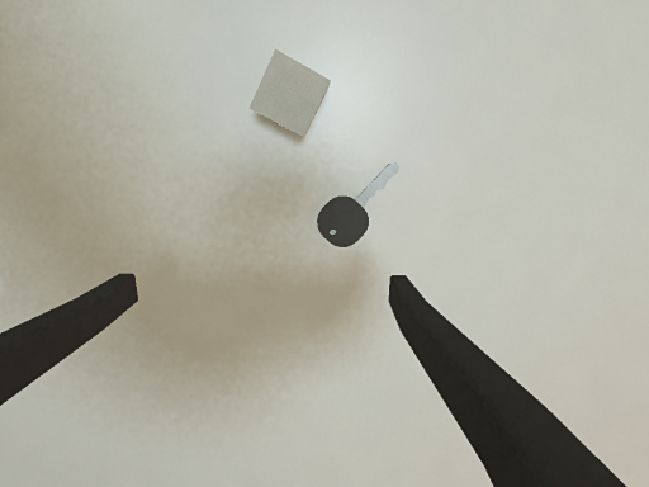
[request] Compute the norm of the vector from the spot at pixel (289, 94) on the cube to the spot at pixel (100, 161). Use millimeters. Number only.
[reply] 113
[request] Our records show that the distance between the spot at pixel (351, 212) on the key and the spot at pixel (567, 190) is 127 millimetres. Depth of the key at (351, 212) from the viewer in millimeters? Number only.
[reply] 211
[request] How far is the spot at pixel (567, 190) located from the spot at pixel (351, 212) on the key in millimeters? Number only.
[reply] 127
